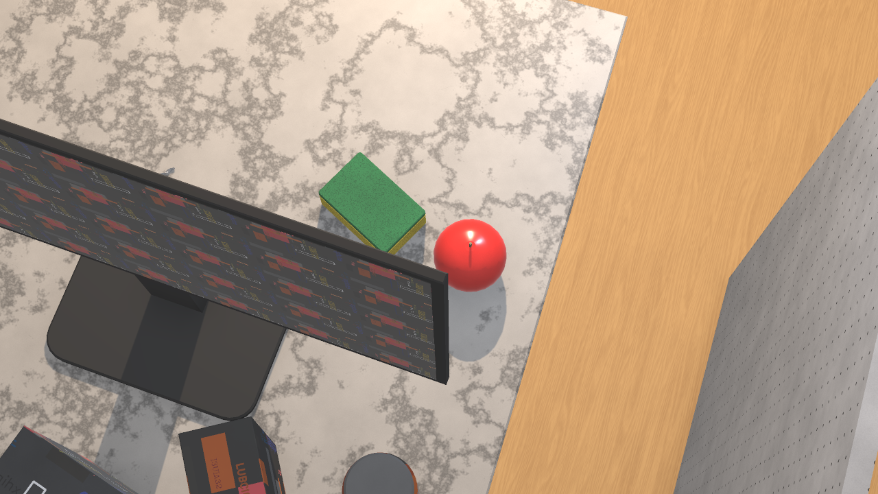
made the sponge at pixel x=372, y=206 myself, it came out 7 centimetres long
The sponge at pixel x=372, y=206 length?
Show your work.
True size ≈ 7.0 cm (given)
So the length is 7.0 cm.
